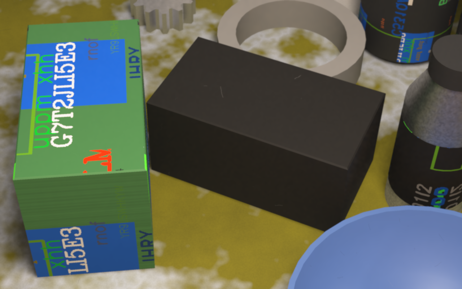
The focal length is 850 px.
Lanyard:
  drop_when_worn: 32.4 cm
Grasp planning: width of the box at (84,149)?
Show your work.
Depth ≈ 42.1 cm
Edges: (15, 152), (147, 144)
Size in the image = sqrt((147 - 15)^2 + (152 - 144)^2) = 132 px
Actual size = depth * size in the image / focal length = 42.1 * 132 / 850 = 6.5 cm
